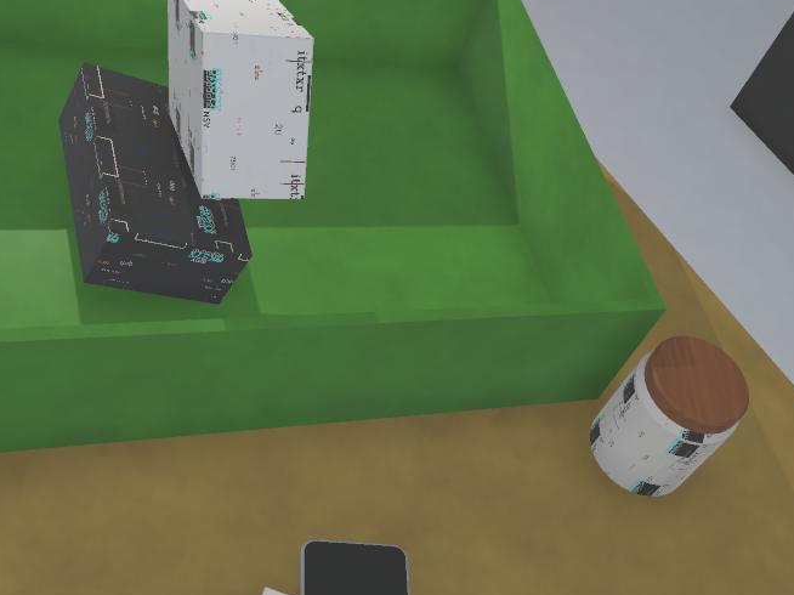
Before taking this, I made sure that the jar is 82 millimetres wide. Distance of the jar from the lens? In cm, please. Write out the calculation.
Physical size = 8.2 cm (from the question)
Edges: (629, 376), (708, 456)
Apparent size = √((708 - 629)² + (456 - 376)²) = 112 px
Focal length ≈ 1020 px
Distance = focal length · physical size / apparent size = 1020 · 8.2 / 112 = 74.7 cm
